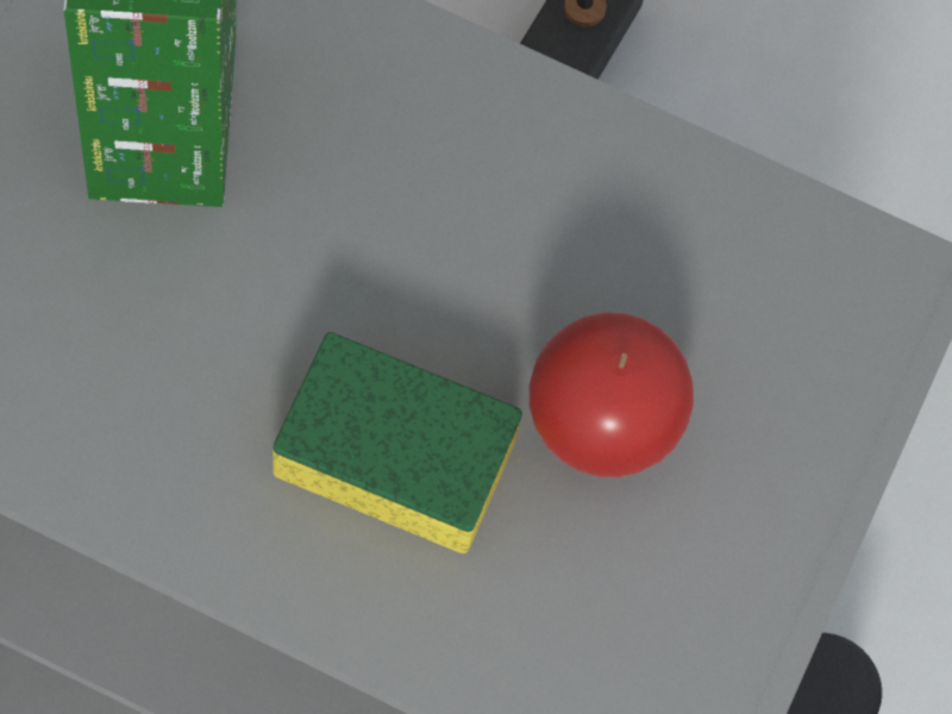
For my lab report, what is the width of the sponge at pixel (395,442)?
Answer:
0.093 m
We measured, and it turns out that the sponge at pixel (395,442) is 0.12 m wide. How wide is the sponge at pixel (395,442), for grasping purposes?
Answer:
0.12 m
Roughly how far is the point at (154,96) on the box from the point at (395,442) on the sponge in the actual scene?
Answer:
0.227 m
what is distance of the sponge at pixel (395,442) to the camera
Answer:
1.395 m
